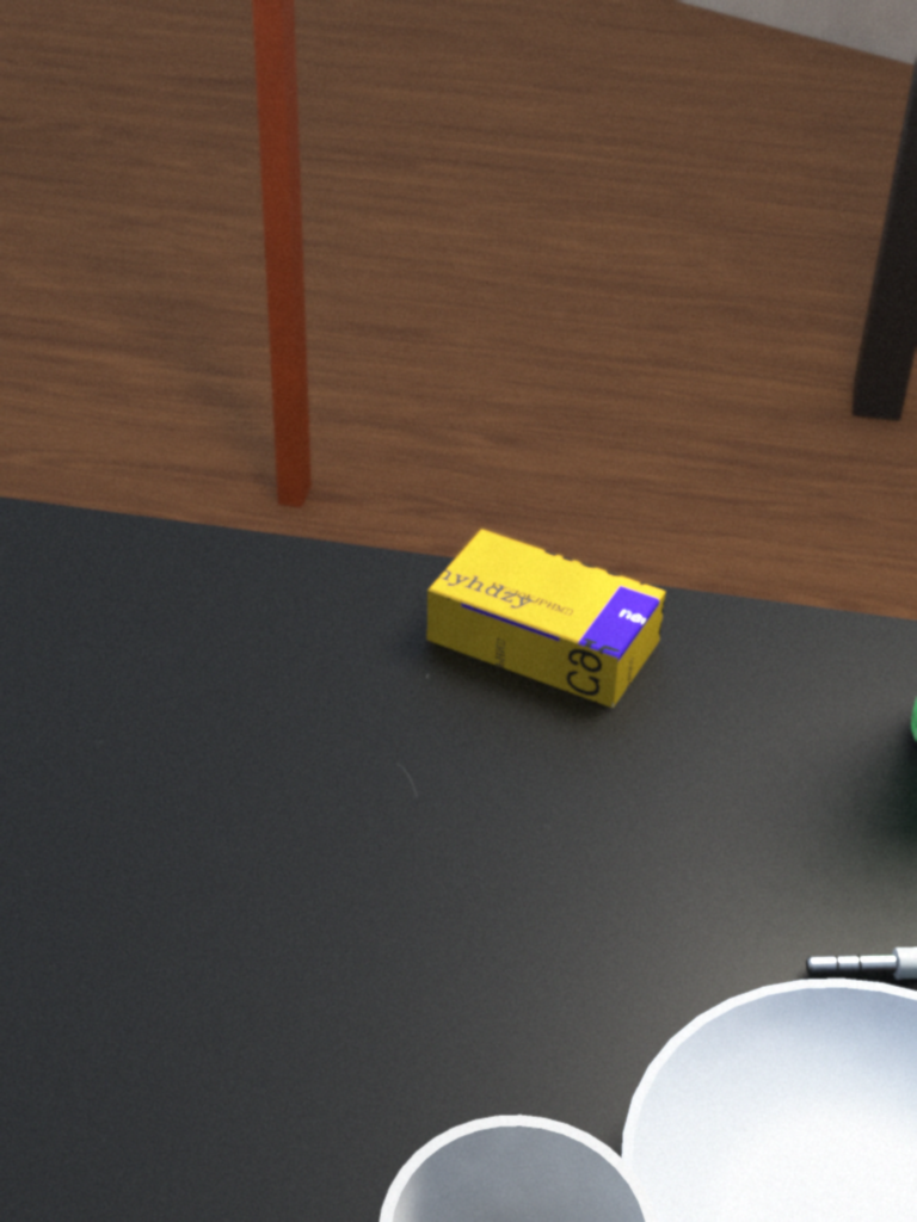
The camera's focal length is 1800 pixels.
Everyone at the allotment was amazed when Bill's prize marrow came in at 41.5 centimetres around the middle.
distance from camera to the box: 70.2 centimetres
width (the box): 5.2 centimetres
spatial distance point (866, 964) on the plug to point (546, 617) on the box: 18.5 centimetres
